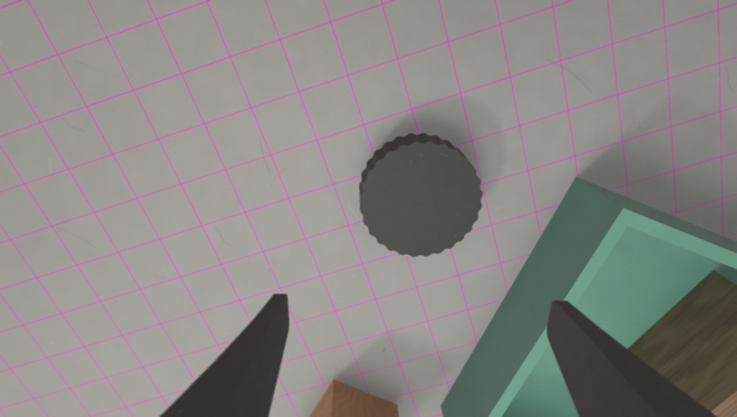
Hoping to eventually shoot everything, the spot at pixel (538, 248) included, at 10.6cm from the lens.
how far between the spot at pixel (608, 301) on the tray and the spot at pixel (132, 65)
roughly 24.9cm
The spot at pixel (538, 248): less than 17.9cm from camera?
no
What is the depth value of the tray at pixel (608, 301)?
roughly 23.2cm
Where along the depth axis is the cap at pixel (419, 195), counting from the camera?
roughly 19.3cm
